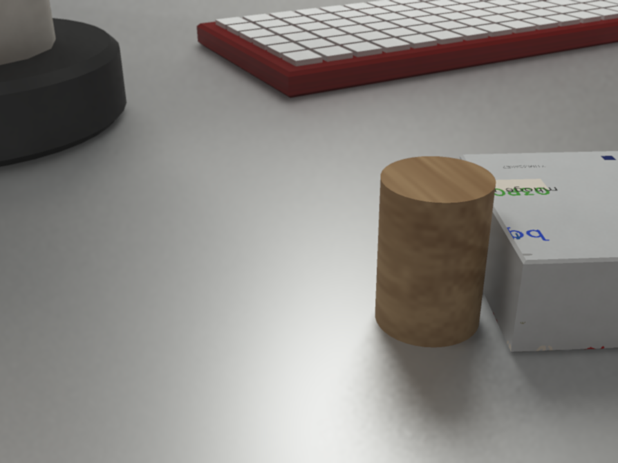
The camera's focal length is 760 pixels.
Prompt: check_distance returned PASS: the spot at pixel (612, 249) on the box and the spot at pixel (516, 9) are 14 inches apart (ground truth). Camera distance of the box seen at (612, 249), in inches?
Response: 7.6 inches

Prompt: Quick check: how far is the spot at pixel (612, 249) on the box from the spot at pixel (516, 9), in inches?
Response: 14 inches

